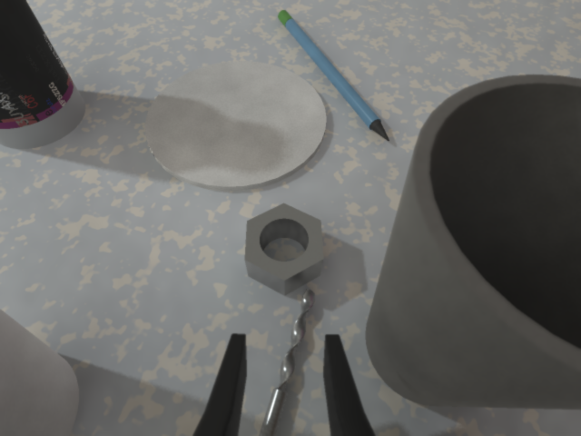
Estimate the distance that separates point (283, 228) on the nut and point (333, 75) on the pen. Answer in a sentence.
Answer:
The 3D distance between point (283, 228) on the nut and point (333, 75) on the pen comes to 5 in.
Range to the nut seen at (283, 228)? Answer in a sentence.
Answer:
The range from the camera to the nut seen at (283, 228) is 6 in.
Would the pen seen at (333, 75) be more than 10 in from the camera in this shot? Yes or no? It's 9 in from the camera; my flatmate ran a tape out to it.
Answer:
No.
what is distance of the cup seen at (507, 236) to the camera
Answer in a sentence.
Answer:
The camera sees the cup seen at (507, 236) at a depth of 5 in.
